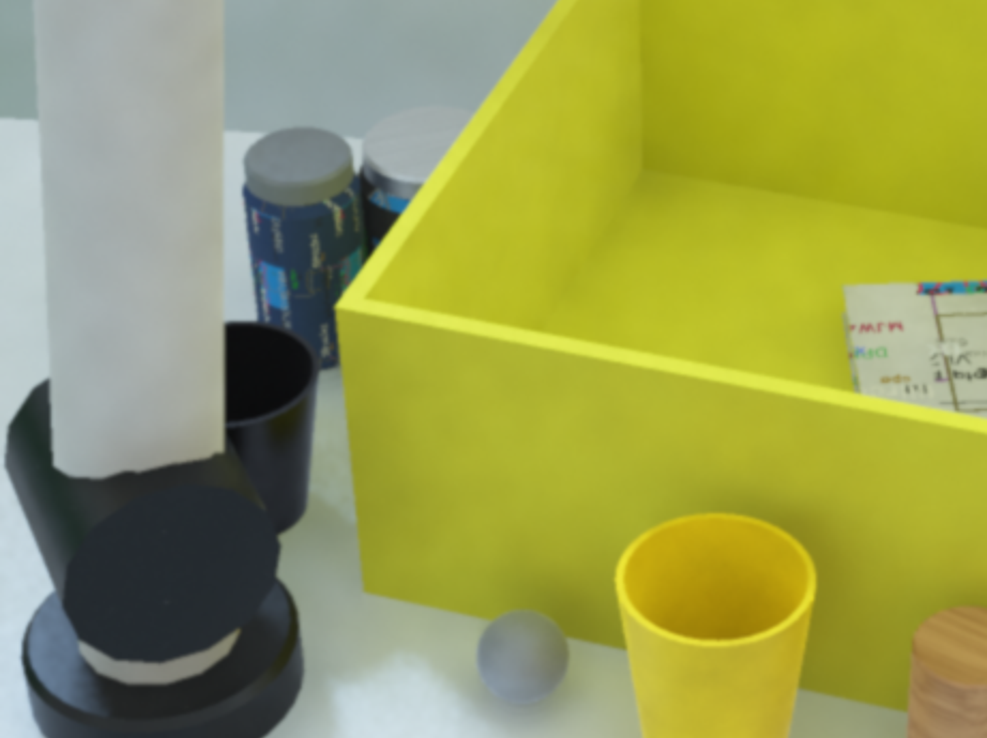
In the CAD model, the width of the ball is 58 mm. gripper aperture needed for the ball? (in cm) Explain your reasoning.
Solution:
Physical span: about 5.8 cm (as stated)
No estimate is needed, so the answer is 5.8 cm.
